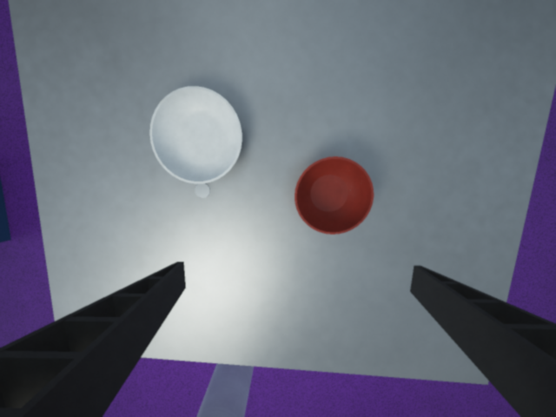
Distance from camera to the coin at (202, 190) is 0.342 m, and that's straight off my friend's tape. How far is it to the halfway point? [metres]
0.171 m.

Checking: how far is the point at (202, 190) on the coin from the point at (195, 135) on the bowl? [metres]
Approximately 0.078 m.

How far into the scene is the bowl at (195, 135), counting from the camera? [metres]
Approximately 0.327 m.

